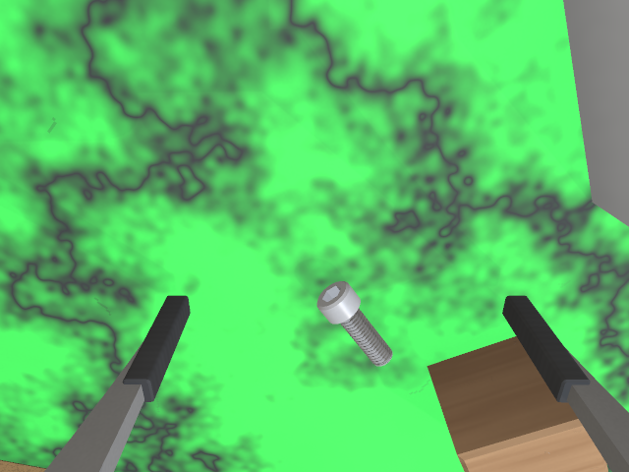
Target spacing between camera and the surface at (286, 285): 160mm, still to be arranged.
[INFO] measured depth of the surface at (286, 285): 149mm
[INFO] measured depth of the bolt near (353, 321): 144mm
